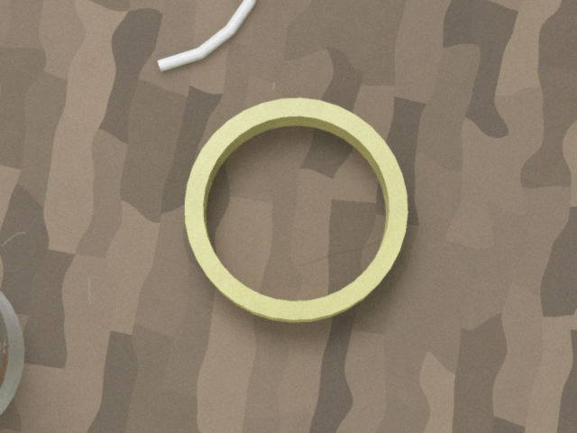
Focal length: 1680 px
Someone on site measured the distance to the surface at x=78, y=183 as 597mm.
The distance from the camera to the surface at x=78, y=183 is 597mm.
